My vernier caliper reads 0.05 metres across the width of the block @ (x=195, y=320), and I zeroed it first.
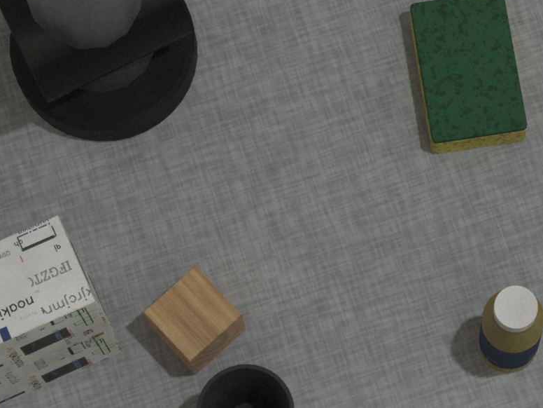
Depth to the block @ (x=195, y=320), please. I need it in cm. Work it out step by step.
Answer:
Actual span ≈ 5.0 cm, as given
Edge pixels: (168, 344), (223, 294)
Apparent span = sqrt((223 - 168)^2 + (344 - 294)^2) = 74 px
Focal length ≈ 2390 px
Depth = focal length * actual span / apparent span = 2390 * 5.0 / 74 = 161.5 cm
